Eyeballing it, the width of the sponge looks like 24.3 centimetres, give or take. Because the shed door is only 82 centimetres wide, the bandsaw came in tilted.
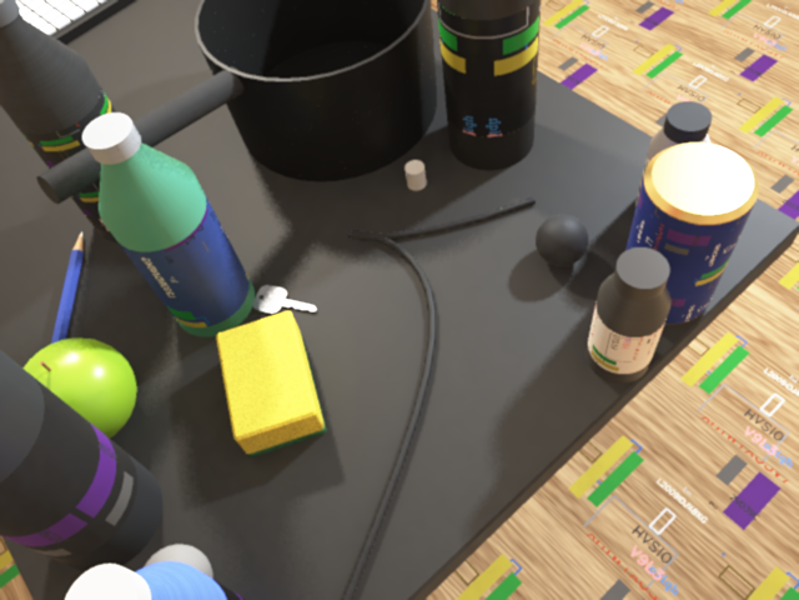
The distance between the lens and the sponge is 48.2 centimetres.
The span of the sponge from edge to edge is 5.9 centimetres.
